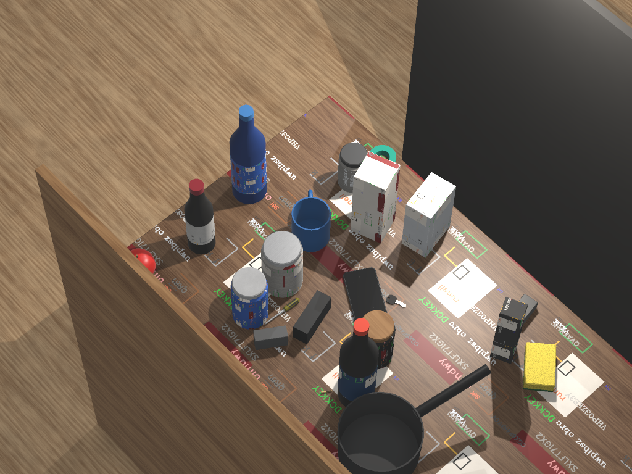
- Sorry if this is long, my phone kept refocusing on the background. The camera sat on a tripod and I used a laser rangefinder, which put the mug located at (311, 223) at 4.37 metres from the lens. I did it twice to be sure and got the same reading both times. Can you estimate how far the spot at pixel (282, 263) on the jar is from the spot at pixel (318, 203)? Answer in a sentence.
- The spot at pixel (282, 263) on the jar and the spot at pixel (318, 203) are 0.26 metres apart.
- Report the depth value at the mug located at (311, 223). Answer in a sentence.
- Along the camera's viewing axis, the mug located at (311, 223) is 4.37 metres out.
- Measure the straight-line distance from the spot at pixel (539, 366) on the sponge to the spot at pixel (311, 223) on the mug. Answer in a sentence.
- The segment joining the spot at pixel (539, 366) on the sponge and the spot at pixel (311, 223) on the mug has a length of 0.71 metres.
